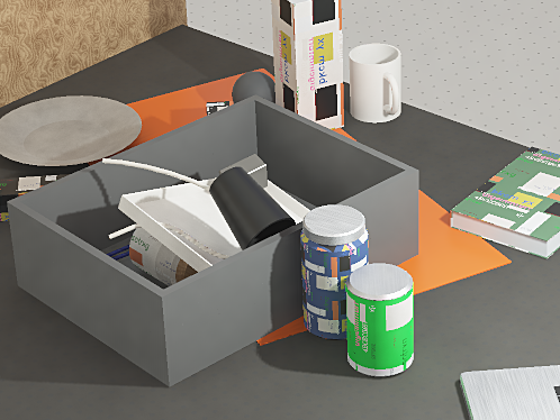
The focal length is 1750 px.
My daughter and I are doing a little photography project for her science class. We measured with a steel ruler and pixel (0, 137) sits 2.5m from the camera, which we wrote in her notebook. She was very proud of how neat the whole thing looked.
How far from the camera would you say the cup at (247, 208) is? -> ~2.02m
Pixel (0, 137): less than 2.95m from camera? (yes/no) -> yes
